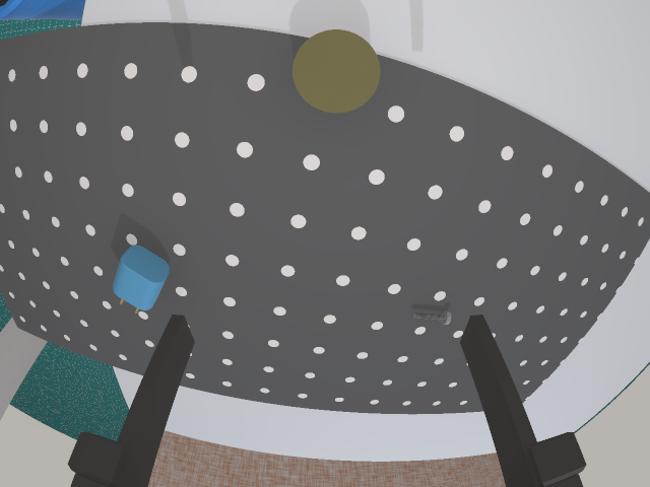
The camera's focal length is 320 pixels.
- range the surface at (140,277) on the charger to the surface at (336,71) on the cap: 15 cm
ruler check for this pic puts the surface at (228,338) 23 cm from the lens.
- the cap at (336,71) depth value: 12 cm
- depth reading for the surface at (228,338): 23 cm
